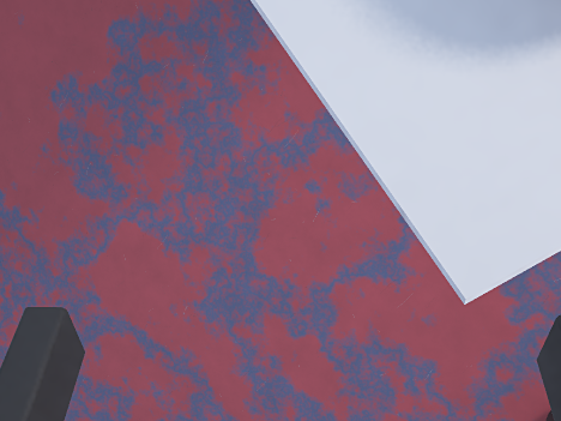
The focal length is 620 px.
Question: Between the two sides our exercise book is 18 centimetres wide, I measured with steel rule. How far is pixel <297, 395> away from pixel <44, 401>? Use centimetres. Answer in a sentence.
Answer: It comes to 100 centimetres.

